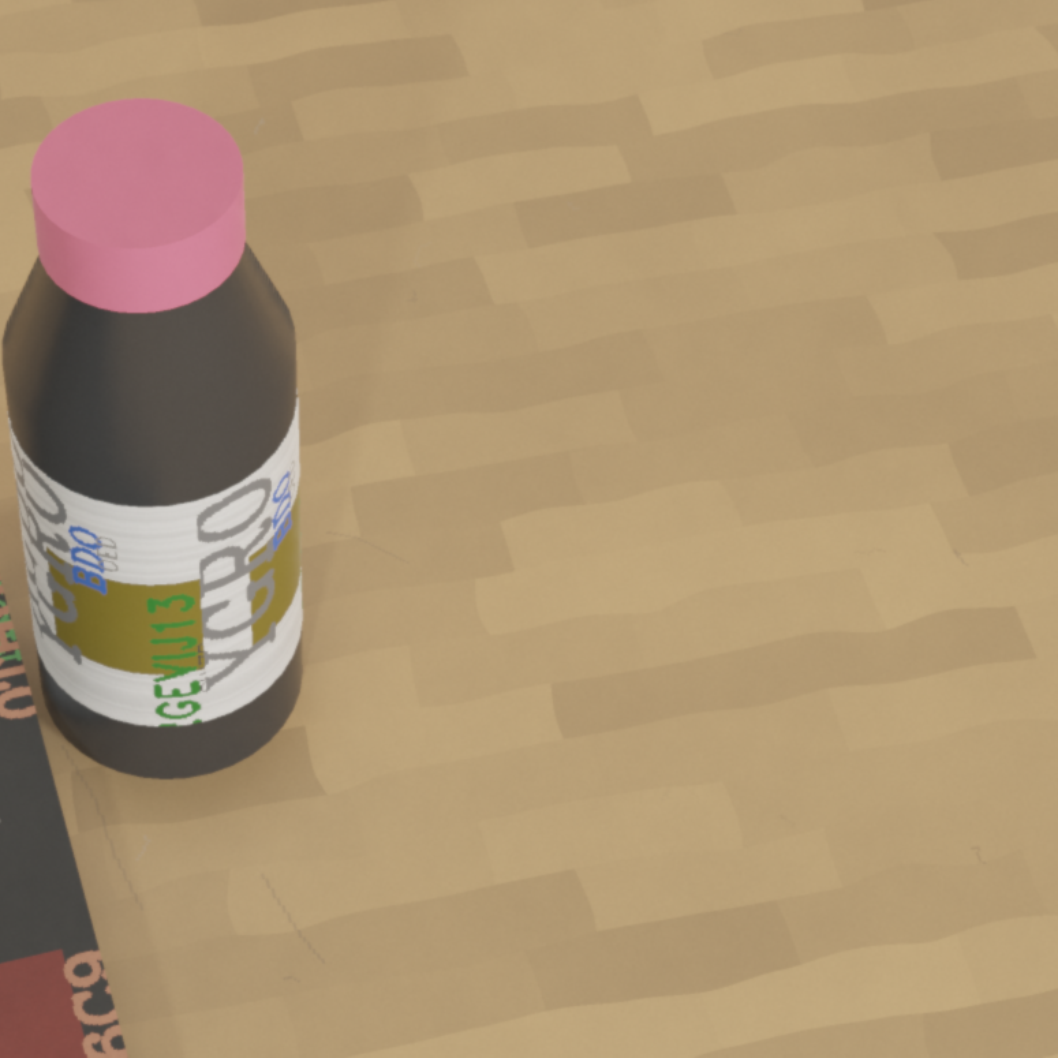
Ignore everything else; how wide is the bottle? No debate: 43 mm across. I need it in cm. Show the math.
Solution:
Real size ≈ 4.3 cm (as stated)
Answer: 4.3 cm
